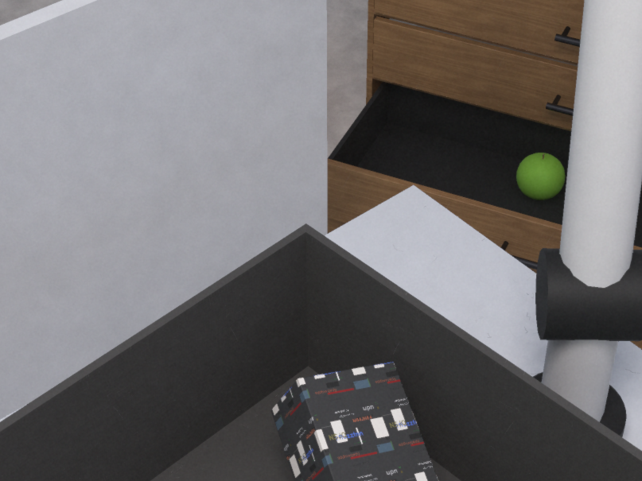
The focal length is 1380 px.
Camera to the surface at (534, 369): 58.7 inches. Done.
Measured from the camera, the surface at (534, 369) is 58.7 inches away.
